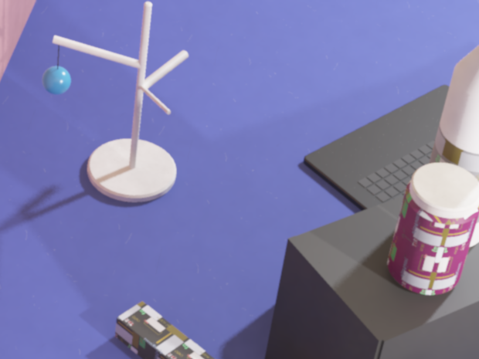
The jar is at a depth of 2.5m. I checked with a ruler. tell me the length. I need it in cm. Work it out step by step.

Depth ≈ 250.0 cm (as stated)
Opposite edges: (415, 292), (453, 165)
Span in the image = sqrt((453 - 415)^2 + (292 - 165)^2) = 133 px
Focal length ≈ 1570 px
True span = depth * span in the image / focal length = 250.0 * 133 / 1570 = 21.2 cm
